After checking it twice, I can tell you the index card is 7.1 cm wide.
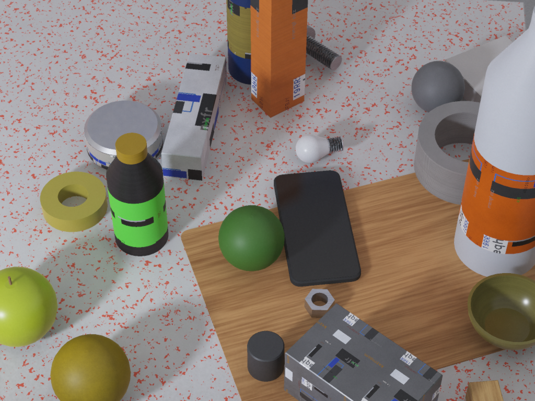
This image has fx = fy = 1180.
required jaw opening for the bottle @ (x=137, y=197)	5.4 cm
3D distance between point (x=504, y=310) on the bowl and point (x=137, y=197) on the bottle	37.8 cm
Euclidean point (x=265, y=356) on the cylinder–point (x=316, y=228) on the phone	18.7 cm
